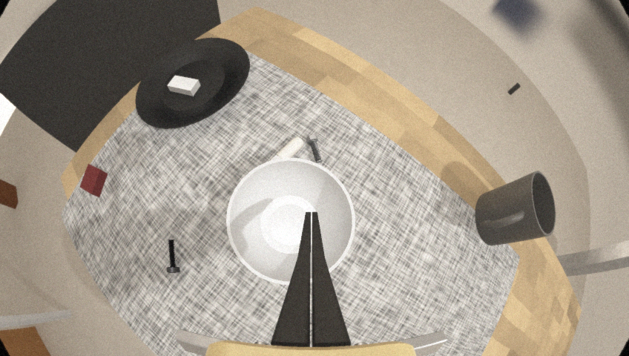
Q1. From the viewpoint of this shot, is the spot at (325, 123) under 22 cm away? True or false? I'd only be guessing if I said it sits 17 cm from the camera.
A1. False.

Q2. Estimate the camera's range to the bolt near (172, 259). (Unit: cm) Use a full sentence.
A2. The depth of the bolt near (172, 259) is 18.6 cm.

